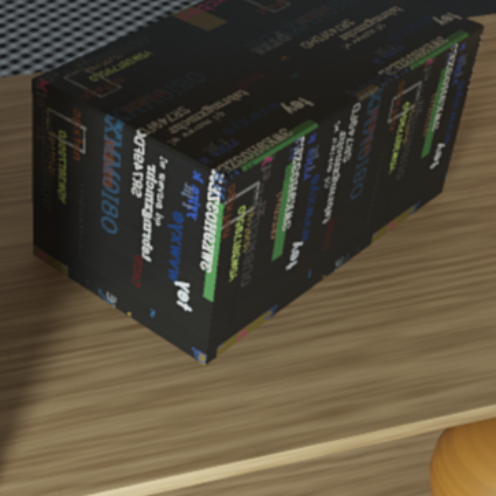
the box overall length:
14.8 cm
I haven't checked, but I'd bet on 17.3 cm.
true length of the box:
14.8 cm
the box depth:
31.4 cm
